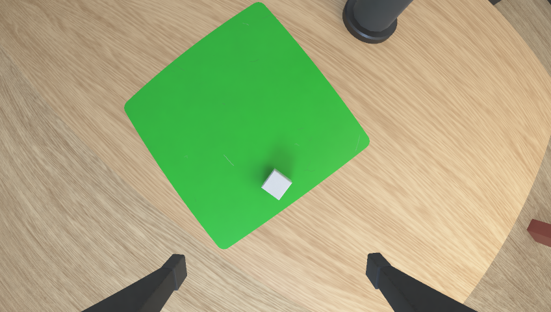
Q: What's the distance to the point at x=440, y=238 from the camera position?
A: 15.5 inches.
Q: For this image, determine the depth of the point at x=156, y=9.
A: 15.3 inches.
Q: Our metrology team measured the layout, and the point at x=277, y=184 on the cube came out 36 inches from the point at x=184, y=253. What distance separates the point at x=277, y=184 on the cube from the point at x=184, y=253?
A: 36 inches.
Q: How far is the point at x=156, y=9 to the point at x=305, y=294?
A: 20.5 inches.
